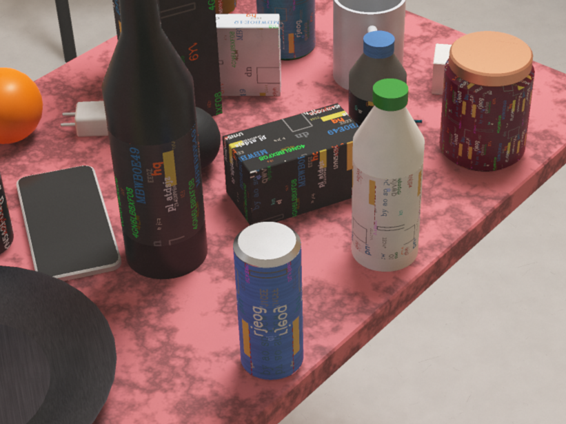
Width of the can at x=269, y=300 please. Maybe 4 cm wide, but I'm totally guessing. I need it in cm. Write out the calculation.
Depth ≈ 98.7 cm
Edge pixels: (236, 302), (302, 299)
Size in the image = √((302 - 236)² + (302 - 299)²) = 66 px
Focal length ≈ 1240 px
Actual size = depth · size in the image / focal length = 98.7 · 66 / 1240 = 5.3 cm
